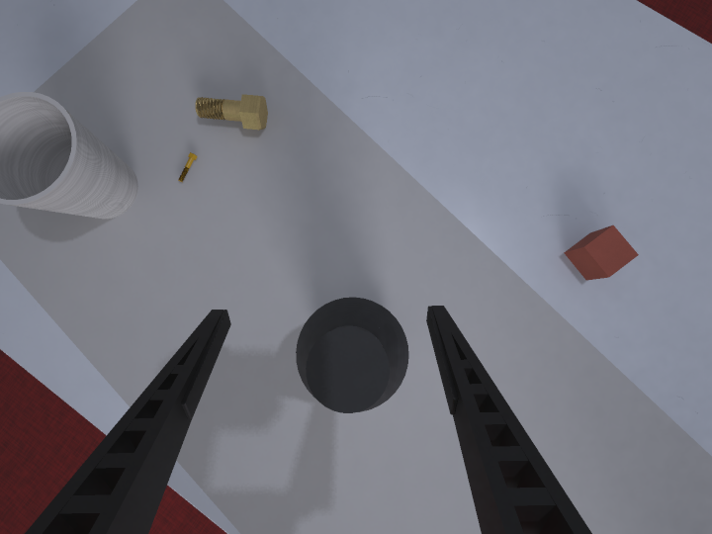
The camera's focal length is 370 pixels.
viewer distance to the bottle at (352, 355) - 13 cm.
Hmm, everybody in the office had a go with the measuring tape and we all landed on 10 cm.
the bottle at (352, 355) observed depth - 10 cm.
